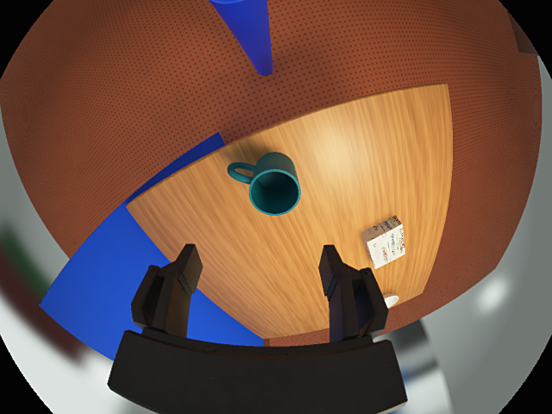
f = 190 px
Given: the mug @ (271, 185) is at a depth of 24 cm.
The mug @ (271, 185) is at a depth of 24 cm.
